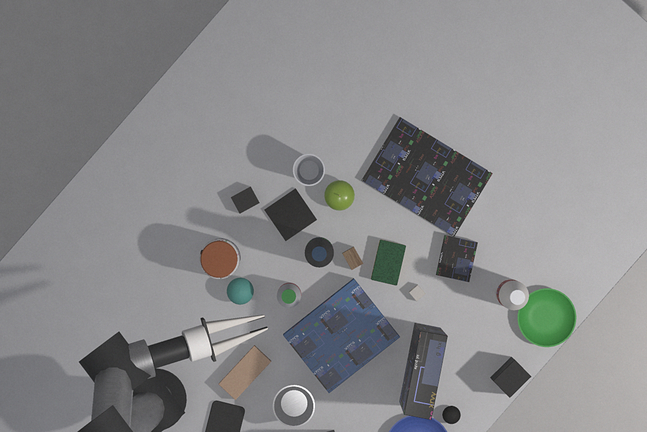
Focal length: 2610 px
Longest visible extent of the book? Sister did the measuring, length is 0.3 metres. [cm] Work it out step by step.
True size ≈ 30.0 cm (given)
Answer: 30.0 cm
